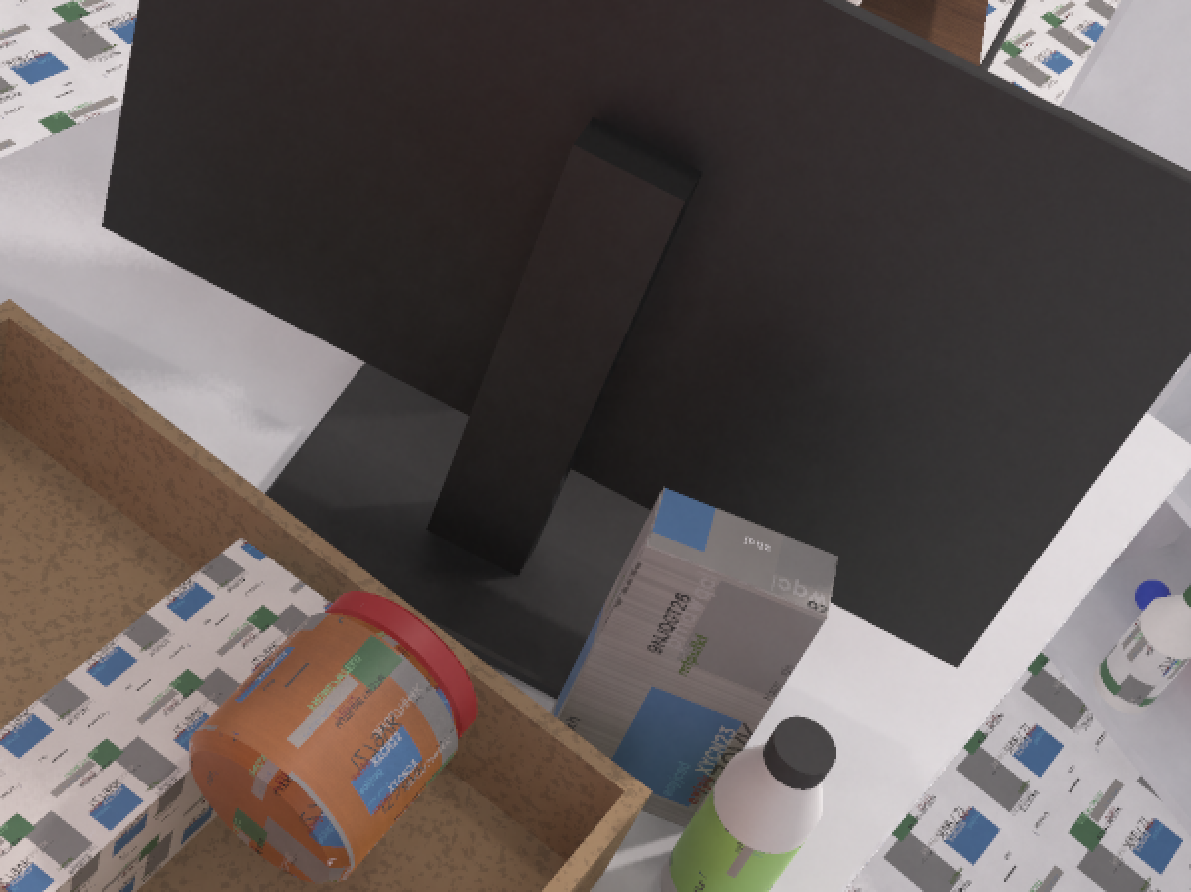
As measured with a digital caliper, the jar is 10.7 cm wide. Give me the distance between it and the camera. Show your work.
True size: about 10.7 cm (as stated)
Edges: (261, 663), (409, 804)
Size in the image = sqrt((409 - 261)^2 + (804 - 663)^2) = 204 px
Focal length: about 1930 px
Depth = focal length * true size / size in the image = 1930 * 10.7 / 204 = 101.2 cm
